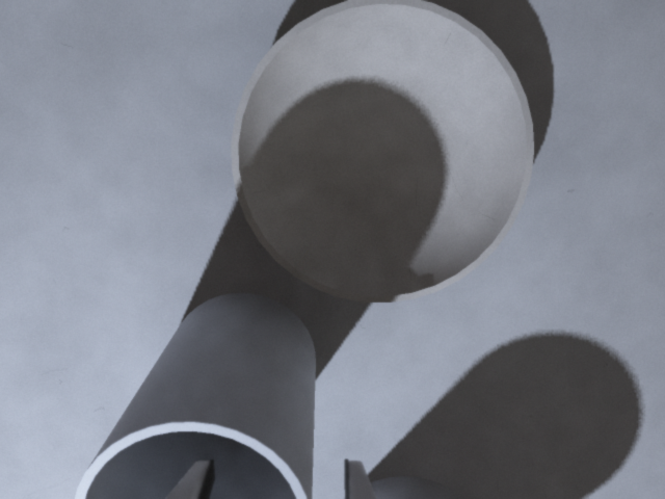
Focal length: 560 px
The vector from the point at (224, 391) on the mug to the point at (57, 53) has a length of 168 millimeters.
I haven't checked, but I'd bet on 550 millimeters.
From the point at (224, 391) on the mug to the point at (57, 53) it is 168 millimeters.
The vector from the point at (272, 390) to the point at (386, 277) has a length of 82 millimeters.
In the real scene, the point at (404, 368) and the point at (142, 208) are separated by 151 millimeters, point to point.
